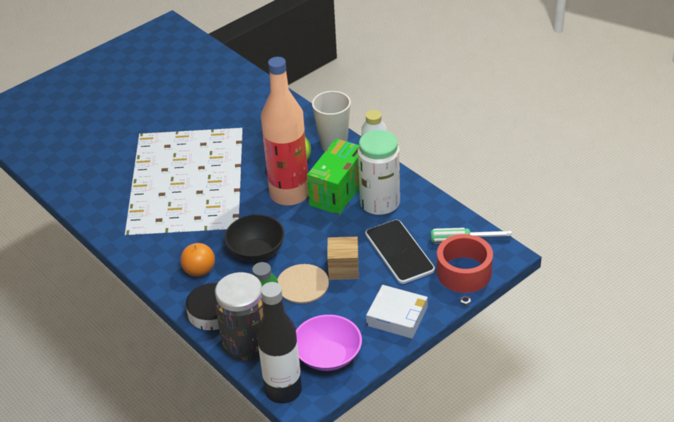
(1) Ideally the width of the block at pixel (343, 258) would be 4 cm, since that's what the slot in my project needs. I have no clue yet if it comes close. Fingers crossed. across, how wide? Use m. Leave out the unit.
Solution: 0.05
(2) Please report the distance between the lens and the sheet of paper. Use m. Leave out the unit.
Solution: 2.24
